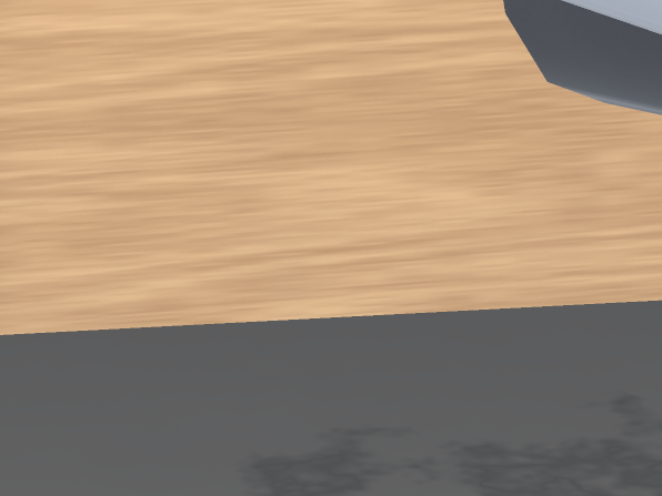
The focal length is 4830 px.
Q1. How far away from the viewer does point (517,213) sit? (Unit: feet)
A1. 6.2

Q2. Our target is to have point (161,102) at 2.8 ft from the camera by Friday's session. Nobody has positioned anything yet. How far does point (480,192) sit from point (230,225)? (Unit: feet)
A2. 0.3

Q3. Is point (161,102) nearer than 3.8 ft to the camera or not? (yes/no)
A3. No.

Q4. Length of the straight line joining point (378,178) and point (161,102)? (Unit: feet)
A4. 0.3

